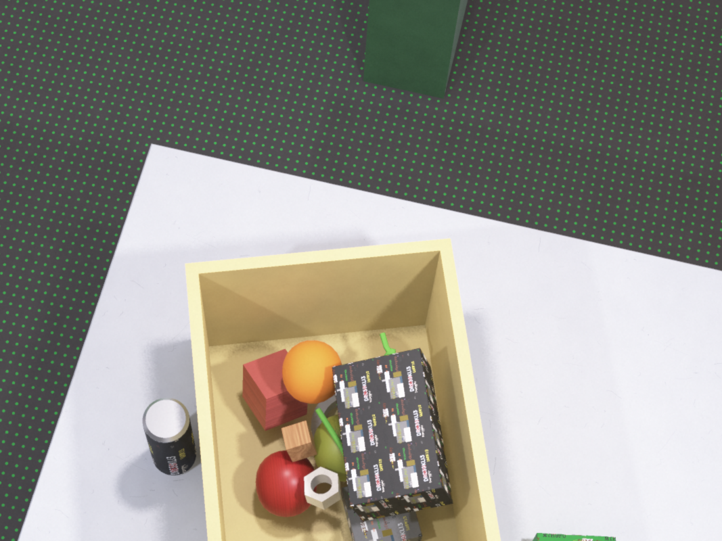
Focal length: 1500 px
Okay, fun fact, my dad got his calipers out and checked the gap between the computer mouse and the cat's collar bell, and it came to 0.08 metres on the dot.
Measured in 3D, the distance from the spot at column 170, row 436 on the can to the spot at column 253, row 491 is 0.16 metres.
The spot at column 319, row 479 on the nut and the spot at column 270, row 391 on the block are 0.12 metres apart.
